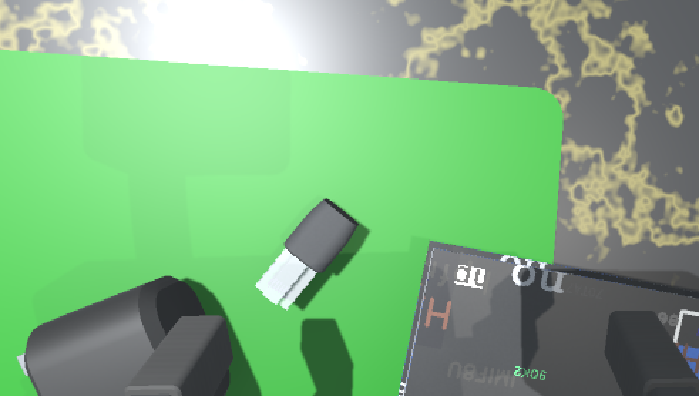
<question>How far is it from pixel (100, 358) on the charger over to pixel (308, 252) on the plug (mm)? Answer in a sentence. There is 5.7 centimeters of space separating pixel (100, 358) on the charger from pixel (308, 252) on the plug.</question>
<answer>It comes to 57mm.</answer>
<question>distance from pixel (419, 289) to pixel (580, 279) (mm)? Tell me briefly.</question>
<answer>51mm</answer>
